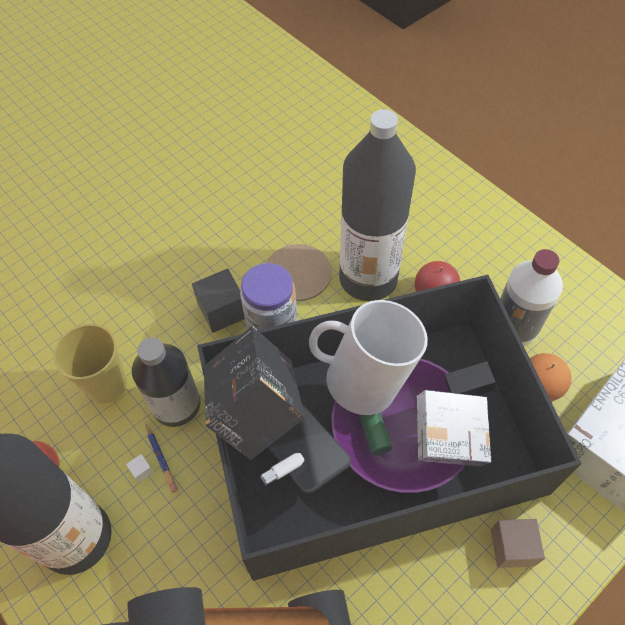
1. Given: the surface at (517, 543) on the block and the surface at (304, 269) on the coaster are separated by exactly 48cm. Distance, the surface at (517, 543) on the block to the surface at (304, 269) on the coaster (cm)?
48
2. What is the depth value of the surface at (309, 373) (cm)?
93.5
